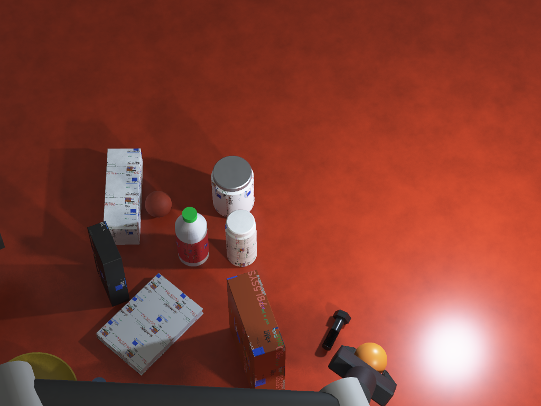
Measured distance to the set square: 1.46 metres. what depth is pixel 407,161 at 3.13 metres.
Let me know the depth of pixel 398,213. 3.06 metres.
